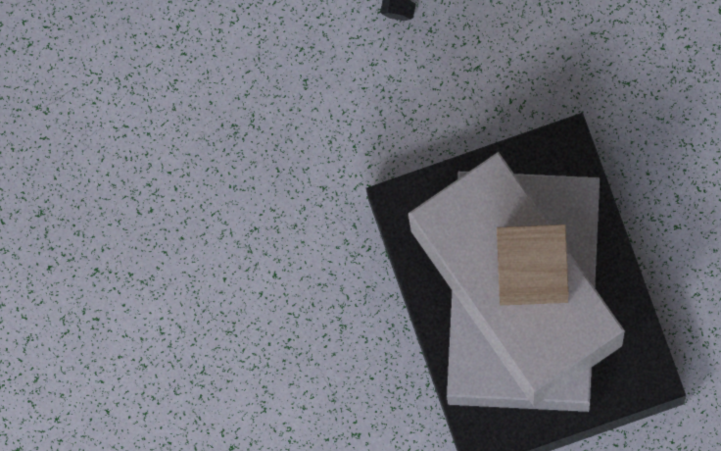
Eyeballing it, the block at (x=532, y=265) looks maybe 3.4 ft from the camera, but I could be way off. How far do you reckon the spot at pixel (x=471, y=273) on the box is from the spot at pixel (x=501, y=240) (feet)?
about 0.1 ft
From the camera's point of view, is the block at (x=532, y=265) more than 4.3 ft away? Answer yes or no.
yes
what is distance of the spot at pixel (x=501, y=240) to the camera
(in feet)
about 5.3 ft
